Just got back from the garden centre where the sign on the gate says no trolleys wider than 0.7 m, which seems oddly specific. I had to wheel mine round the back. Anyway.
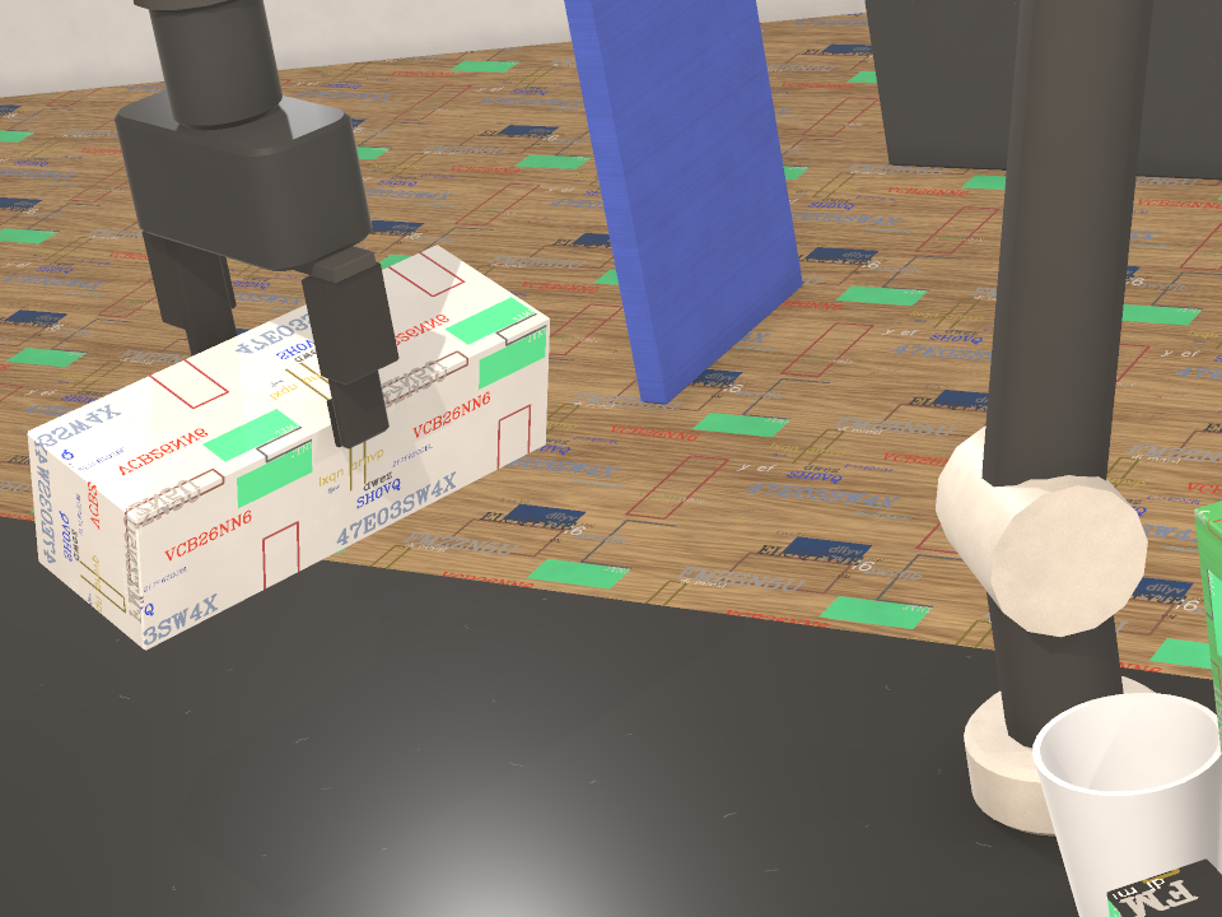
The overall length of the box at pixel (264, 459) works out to 0.2 m.
